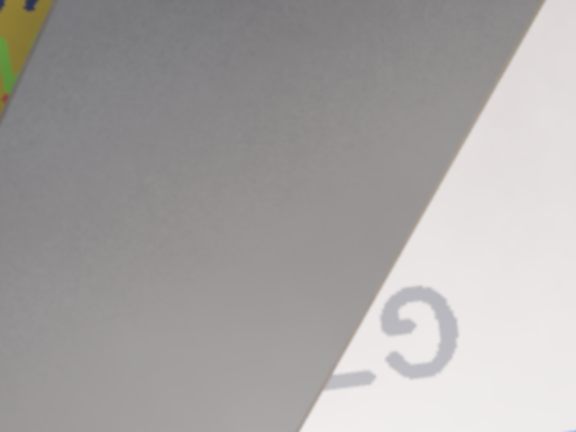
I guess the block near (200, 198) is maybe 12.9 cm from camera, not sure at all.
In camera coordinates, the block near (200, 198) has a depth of 12.4 cm.
